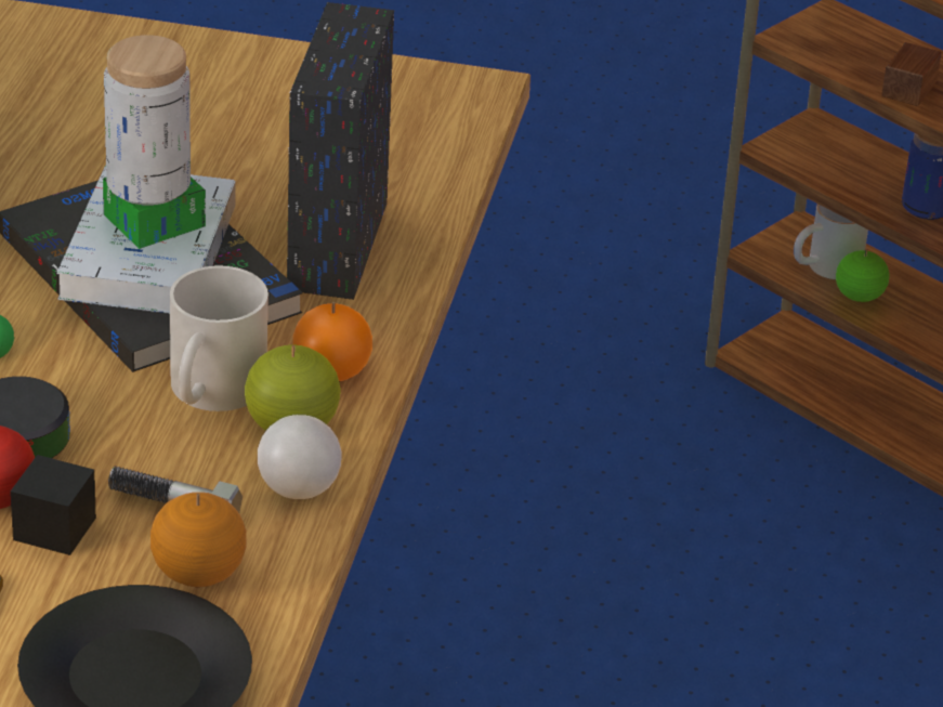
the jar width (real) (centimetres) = 7
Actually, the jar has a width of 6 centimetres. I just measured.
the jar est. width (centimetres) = 6
